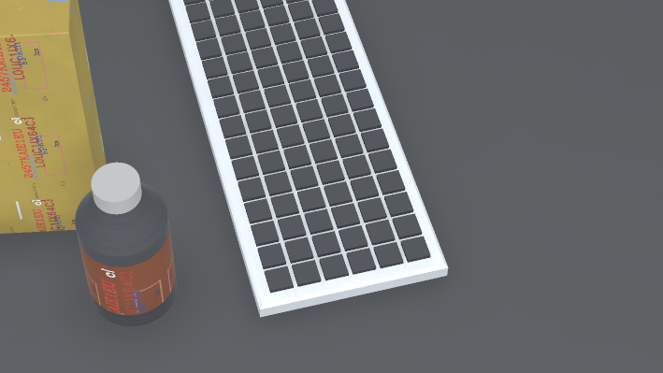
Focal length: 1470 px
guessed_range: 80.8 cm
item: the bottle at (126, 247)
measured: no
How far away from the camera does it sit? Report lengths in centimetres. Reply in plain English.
The camera is separated from the bottle at (126, 247) by 91.2 cm.
